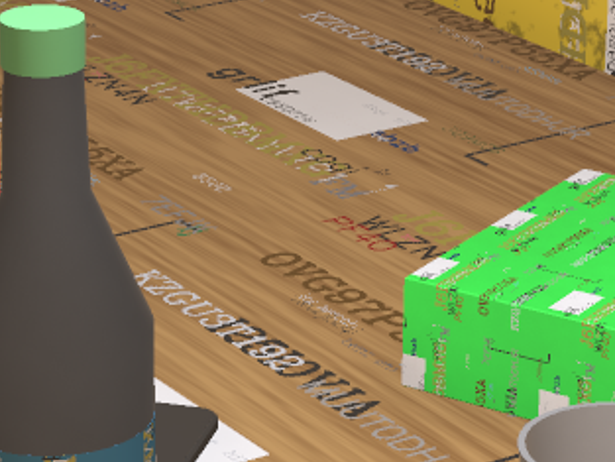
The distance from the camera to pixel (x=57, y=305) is 1.011 meters.
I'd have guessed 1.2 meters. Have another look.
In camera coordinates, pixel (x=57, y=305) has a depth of 1.011 meters.
